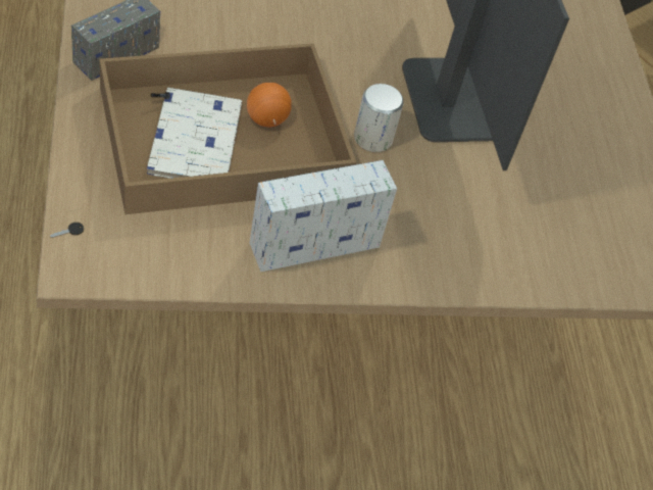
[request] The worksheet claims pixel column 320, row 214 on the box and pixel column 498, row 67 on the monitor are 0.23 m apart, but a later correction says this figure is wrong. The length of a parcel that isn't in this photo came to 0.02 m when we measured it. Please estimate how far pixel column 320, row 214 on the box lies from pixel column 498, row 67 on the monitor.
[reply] 0.42 m
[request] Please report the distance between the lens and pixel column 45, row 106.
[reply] 3.08 m
